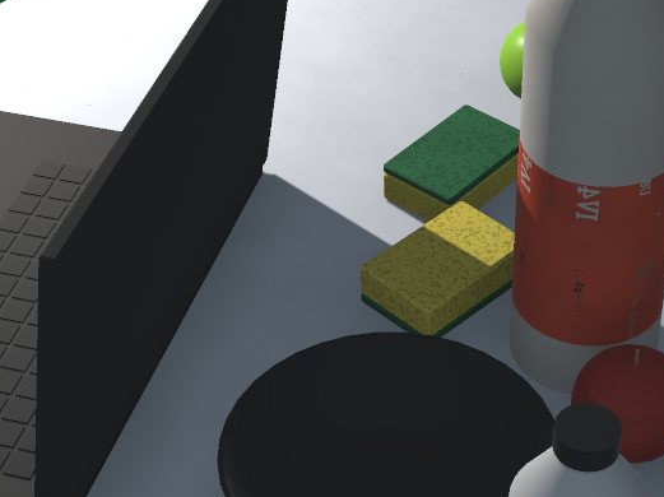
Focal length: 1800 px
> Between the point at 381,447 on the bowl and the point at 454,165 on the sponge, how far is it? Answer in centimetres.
They're about 23.1 centimetres apart.
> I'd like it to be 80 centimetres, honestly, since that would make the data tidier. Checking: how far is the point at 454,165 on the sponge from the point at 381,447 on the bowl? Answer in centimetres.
It's about 23.1 centimetres.
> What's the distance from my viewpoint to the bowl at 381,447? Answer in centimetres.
Roughly 100.8 centimetres.
